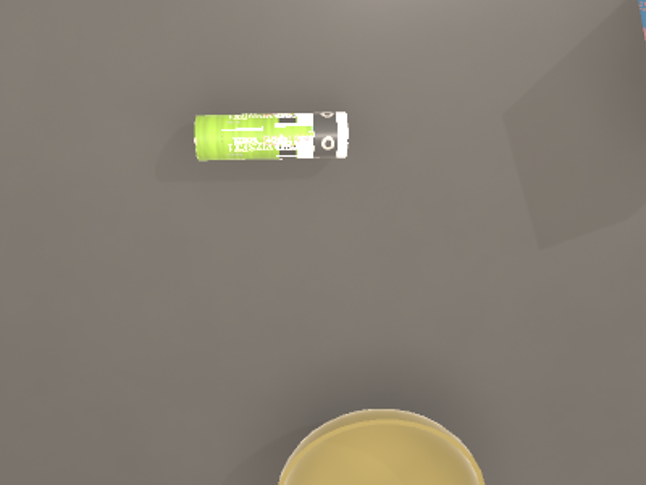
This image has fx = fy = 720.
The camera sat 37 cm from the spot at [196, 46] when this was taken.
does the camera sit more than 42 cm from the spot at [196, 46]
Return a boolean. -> false
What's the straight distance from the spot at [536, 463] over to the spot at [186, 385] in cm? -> ~24 cm
